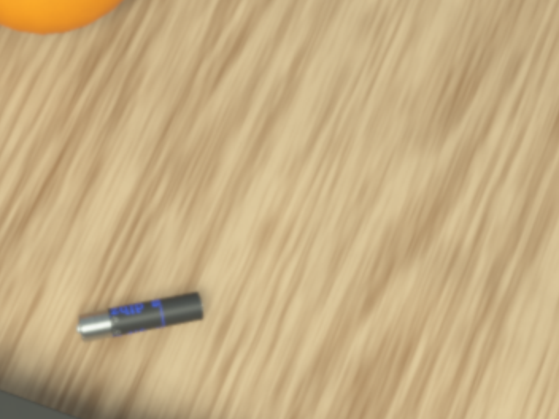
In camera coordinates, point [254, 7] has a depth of 35 inches.
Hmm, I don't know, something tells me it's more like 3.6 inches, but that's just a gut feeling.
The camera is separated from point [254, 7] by 35 inches.
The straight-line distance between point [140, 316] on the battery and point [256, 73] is 4.5 inches.
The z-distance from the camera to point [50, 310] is 32.6 inches.
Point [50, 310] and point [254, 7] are 5.9 inches apart.
